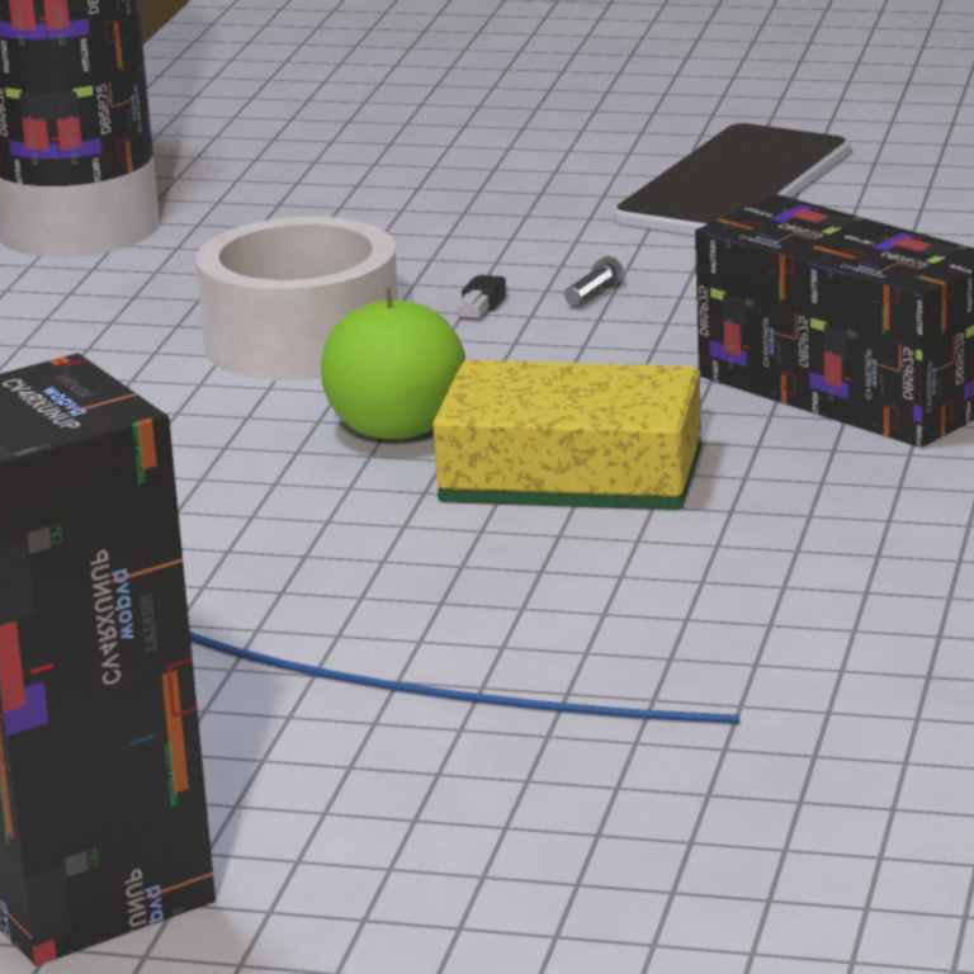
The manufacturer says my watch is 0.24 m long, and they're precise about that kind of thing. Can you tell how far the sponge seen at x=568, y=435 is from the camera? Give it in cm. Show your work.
Actual size: about 12.1 cm
Edge pixels: (434, 431), (700, 438)
Size in pixels = sqrt((700 - 434)^2 + (438 - 431)^2) = 266 px
Focal length: about 3450 px
Distance = focal length * actual size / size in pixels = 3450 * 12.1 / 266 = 156.9 cm
